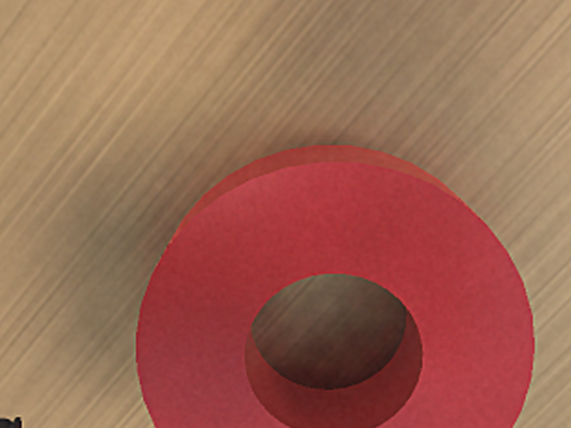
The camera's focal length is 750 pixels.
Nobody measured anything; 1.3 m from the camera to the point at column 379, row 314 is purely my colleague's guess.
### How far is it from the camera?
Somewhere near 0.153 m.

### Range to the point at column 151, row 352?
Looks like 0.135 m.

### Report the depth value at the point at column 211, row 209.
It's roughly 0.128 m from the lens.

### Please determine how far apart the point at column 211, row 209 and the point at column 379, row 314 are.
roughly 0.046 m

